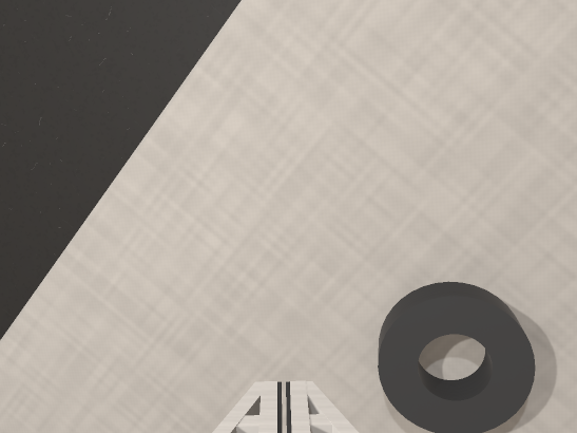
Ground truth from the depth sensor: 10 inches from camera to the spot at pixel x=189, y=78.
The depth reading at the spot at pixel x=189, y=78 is 10 inches.
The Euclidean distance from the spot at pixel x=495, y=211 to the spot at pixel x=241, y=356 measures 5.3 inches.
